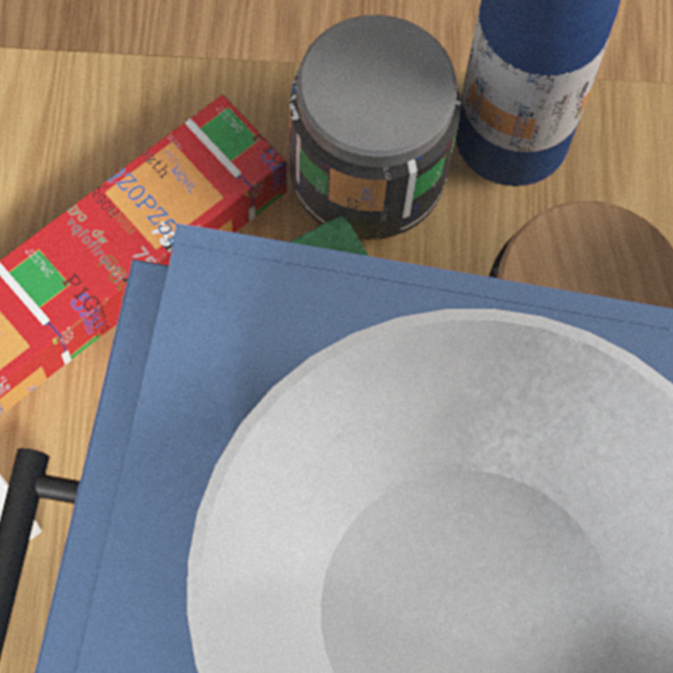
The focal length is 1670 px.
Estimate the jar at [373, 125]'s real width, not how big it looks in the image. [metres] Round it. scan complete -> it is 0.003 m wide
That 0.003 m doesn't fit this picture. I'd estimate 0.08 m.
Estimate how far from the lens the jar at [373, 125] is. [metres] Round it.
0.76 m
